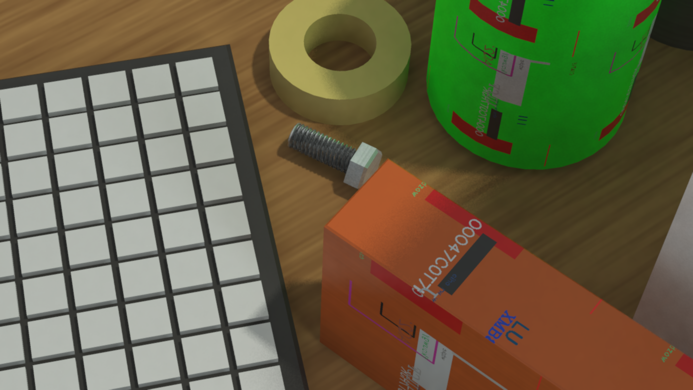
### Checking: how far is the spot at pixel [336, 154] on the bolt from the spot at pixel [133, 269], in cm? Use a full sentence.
Taking depth into account, the spot at pixel [336, 154] on the bolt and the spot at pixel [133, 269] are 10 cm apart.

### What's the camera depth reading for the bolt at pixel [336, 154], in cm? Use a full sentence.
The distance from the camera to the bolt at pixel [336, 154] is 63.2 cm.

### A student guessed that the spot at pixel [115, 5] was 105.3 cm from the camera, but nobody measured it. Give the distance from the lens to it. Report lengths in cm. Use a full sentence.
Measured from the camera, the spot at pixel [115, 5] is 68.8 cm away.

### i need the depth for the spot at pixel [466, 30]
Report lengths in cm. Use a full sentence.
The camera is separated from the spot at pixel [466, 30] by 58.8 cm.

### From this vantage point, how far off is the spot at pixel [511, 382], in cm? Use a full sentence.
Seen from the camera, the spot at pixel [511, 382] lies at a depth of 51.2 cm.

